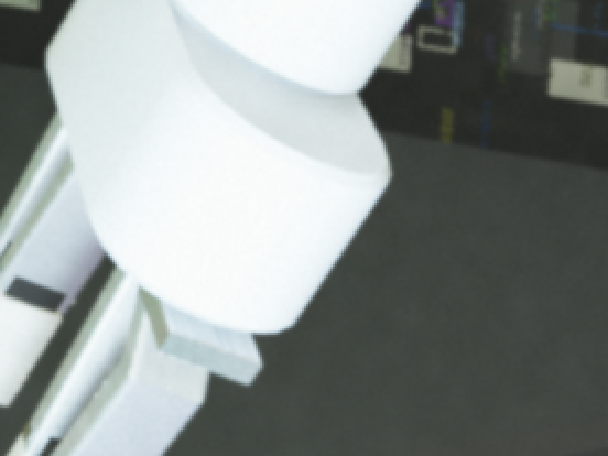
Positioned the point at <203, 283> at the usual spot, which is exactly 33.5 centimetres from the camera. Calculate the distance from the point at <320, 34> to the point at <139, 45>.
3.1 centimetres
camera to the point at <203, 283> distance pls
33.5 centimetres
